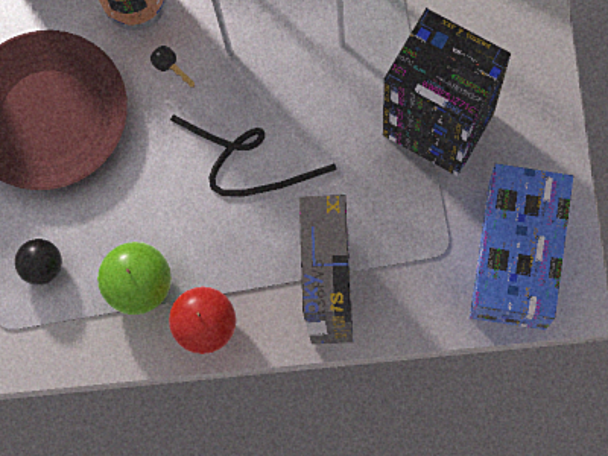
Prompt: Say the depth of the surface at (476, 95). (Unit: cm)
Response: 123 cm

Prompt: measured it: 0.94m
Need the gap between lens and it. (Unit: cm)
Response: 94 cm

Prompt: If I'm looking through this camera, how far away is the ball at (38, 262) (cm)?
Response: 104 cm

